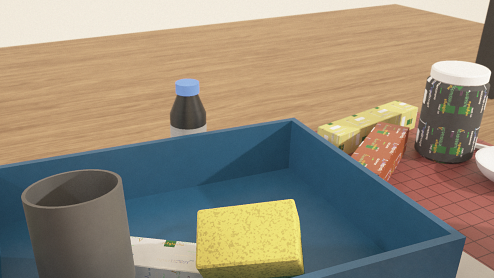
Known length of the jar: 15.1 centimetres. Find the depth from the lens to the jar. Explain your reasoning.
Physical span ≈ 15.1 cm (your figure)
Edges: (442, 163), (462, 61)
Apparent span = sqrt((462 - 442)^2 + (163 - 61)^2) = 104 px
Focal length ≈ 520 px
Depth = focal length * physical span / apparent span = 520 * 15.1 / 104 = 75.5 cm
